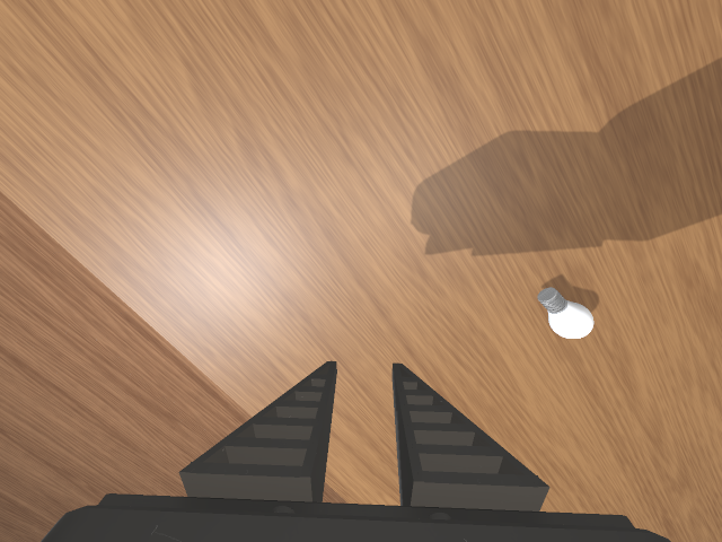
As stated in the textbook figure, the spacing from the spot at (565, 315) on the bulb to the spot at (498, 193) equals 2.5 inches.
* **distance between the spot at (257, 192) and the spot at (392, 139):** 2.5 inches
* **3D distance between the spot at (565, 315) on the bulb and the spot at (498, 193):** 2.5 inches
